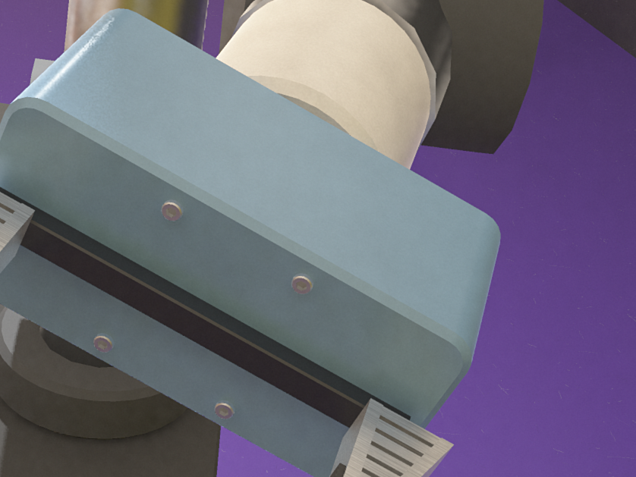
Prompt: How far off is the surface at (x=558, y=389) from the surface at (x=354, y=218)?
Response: About 194.7 cm.

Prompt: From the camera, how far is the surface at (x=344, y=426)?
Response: About 32 cm.

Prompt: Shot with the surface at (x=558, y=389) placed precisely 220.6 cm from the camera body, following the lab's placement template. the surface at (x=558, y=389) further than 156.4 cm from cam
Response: Yes.

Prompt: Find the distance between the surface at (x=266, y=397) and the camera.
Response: About 32.1 cm.

